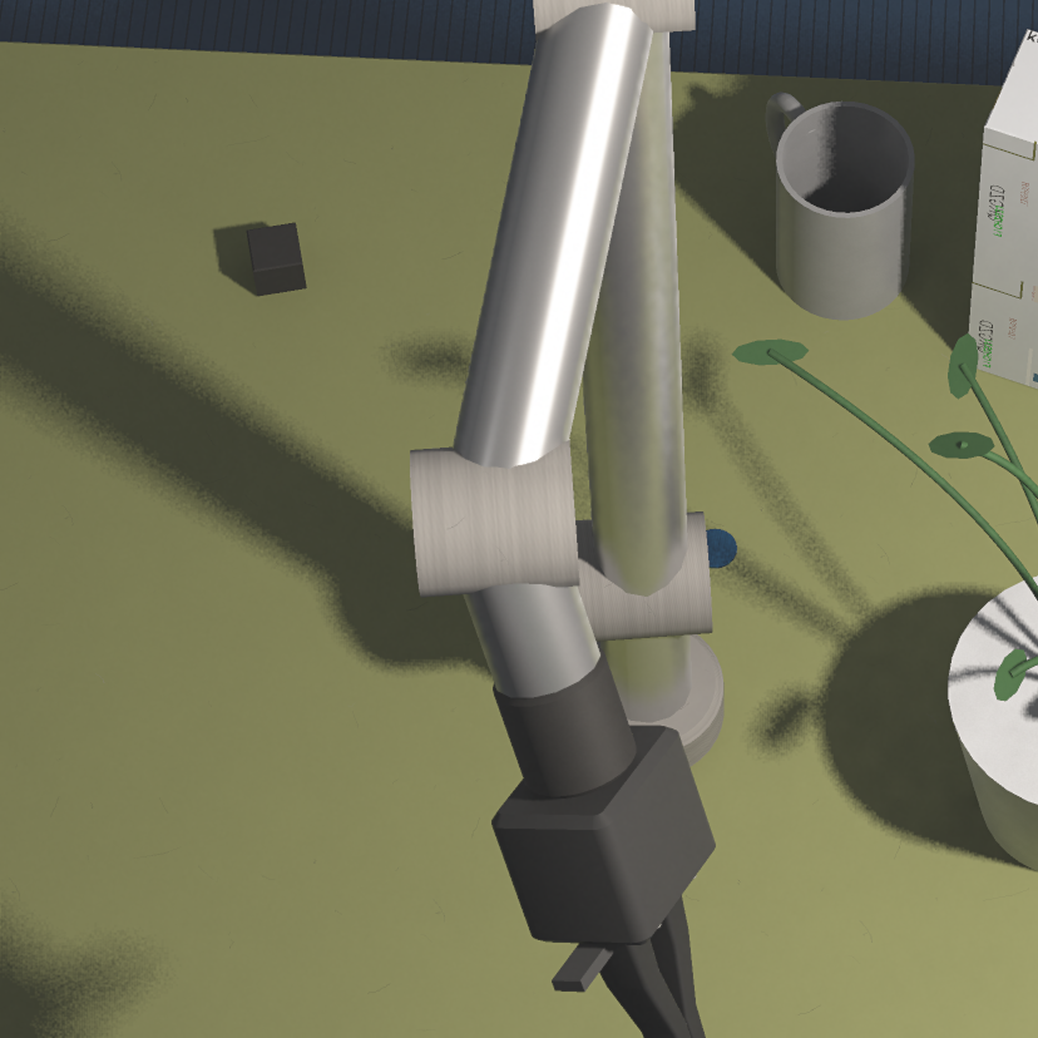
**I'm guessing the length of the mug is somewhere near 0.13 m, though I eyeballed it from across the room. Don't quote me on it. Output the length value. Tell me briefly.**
Estimated 0.12 m.

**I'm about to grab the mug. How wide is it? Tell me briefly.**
The mug: about 0.07 m.

